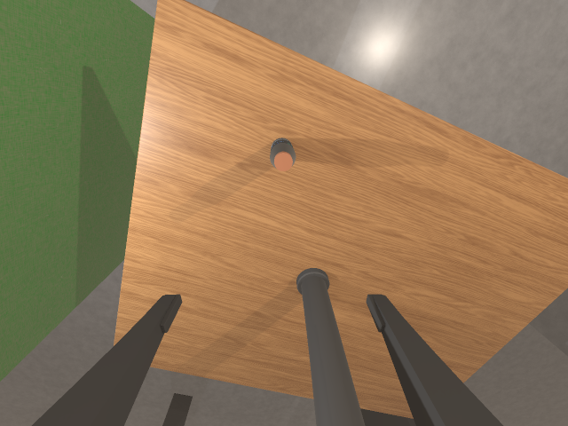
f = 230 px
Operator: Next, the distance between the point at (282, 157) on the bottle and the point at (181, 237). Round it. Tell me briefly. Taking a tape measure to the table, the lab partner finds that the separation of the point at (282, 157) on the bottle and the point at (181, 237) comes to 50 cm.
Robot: I get 50 cm.
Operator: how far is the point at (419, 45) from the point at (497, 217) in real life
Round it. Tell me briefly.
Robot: It comes to 145 cm.
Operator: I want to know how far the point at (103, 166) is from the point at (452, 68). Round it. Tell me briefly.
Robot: 229 cm
